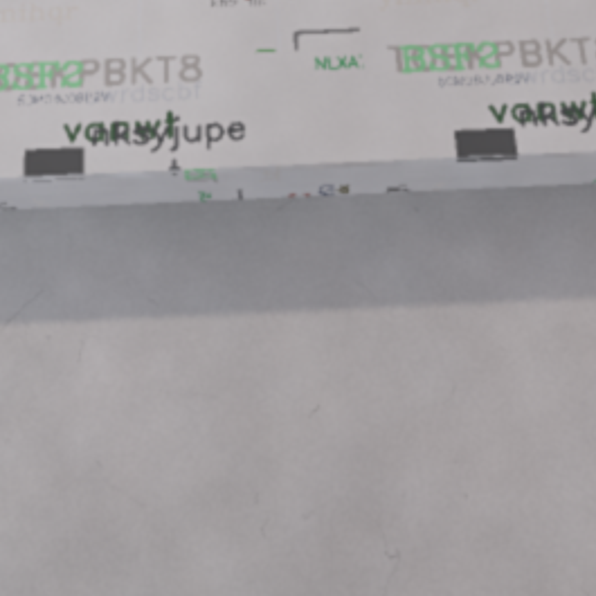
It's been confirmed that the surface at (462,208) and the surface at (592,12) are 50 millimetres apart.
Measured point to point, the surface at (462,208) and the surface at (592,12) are 50 millimetres apart.
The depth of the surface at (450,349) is 174 millimetres.
